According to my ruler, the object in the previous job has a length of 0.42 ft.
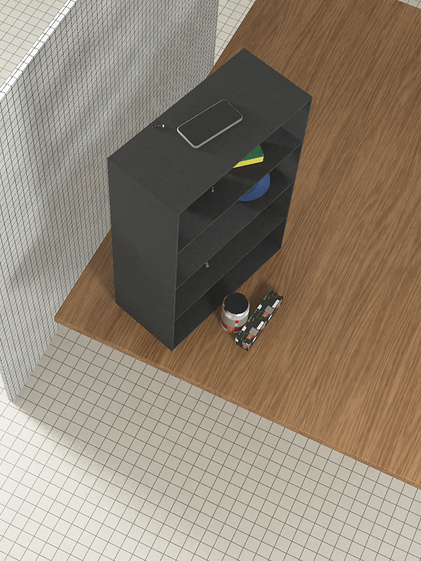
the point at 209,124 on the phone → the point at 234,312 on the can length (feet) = 2
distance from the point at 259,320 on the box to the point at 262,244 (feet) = 0.9
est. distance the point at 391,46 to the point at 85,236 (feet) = 4
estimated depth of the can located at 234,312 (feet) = 9.2
